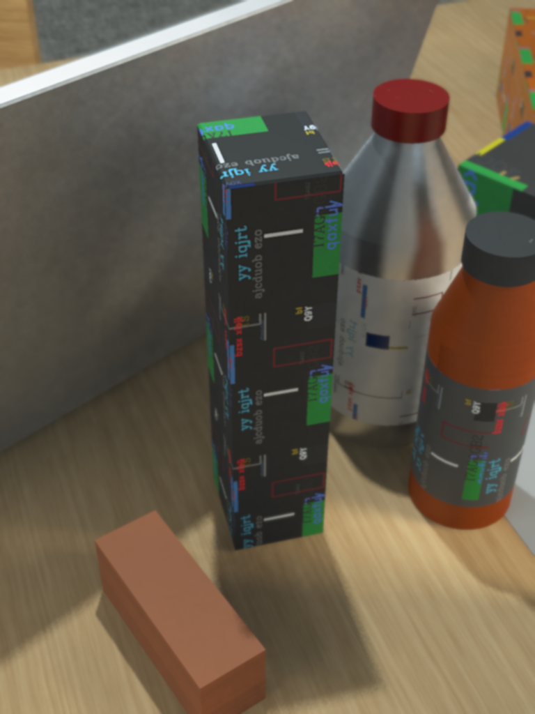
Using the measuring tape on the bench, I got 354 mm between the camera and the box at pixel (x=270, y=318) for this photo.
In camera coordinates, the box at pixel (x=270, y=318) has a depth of 354 mm.
